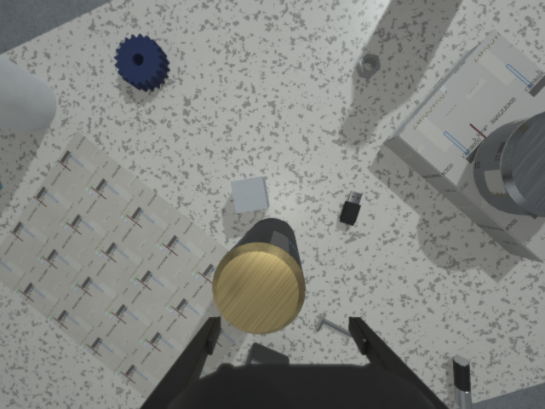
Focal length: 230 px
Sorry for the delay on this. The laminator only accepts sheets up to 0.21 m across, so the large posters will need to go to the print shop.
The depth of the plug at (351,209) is 0.241 m.
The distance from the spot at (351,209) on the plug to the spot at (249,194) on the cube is 0.109 m.
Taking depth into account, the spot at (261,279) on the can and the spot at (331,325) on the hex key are 0.177 m apart.
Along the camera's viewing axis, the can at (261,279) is 0.122 m out.
